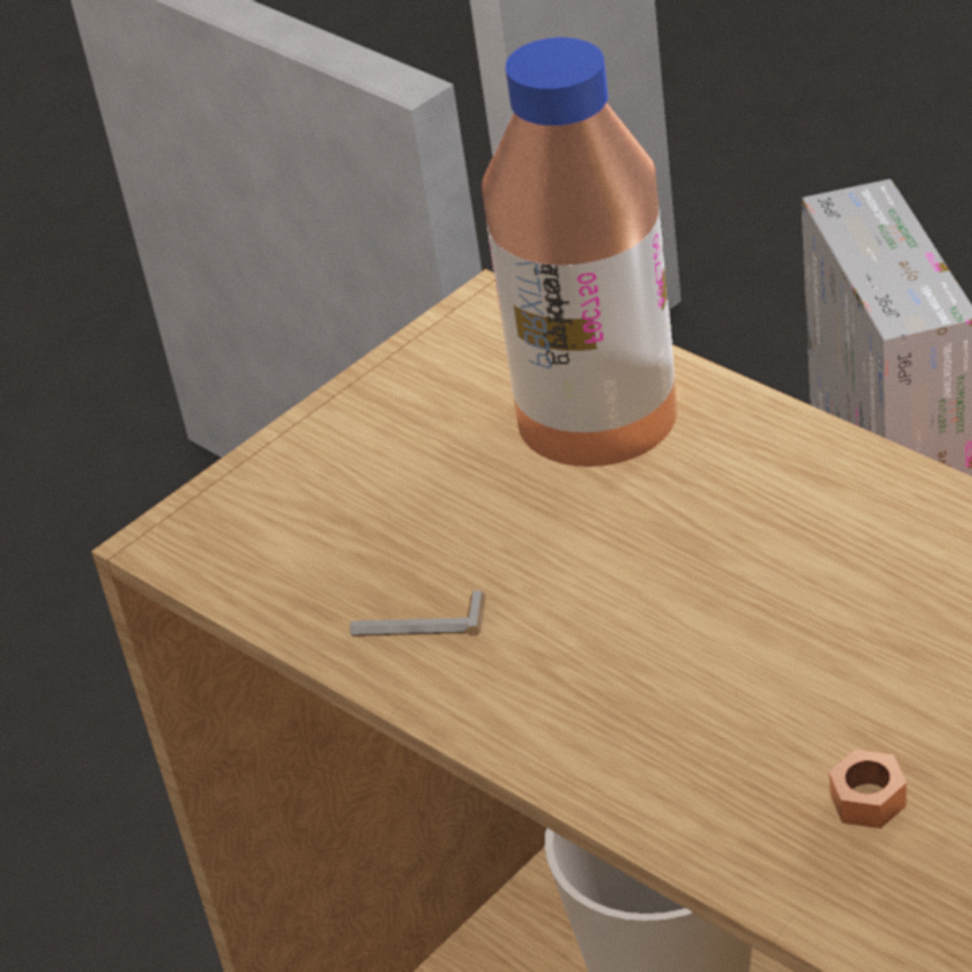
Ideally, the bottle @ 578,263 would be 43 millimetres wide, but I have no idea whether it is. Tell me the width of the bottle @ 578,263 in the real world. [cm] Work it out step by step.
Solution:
Depth ≈ 74.9 cm
Edge pixels: (493, 260), (662, 243)
Span in pixels = √((662 − 493)² + (260 − 243)²) = 170 px
Focal length ≈ 2380 px
Real span = depth × span in pixels / focal length = 74.9 × 170 / 2380 = 5.4 cm
